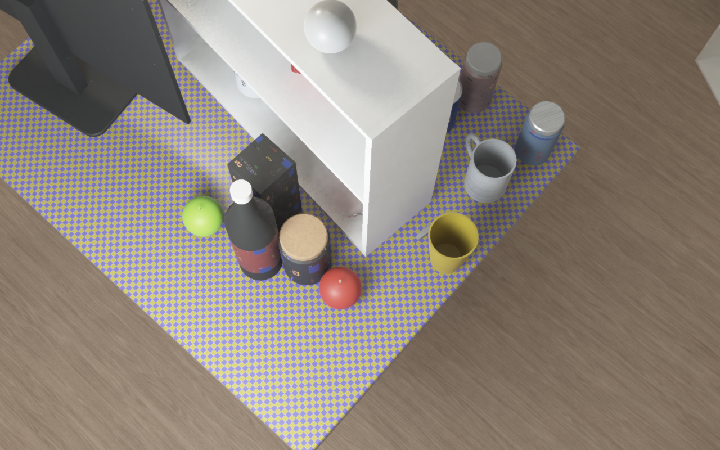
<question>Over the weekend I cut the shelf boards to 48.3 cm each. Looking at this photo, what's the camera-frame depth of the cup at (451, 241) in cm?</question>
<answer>~150.1 centimeters</answer>
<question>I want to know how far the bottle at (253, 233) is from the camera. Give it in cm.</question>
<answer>~130 centimeters</answer>
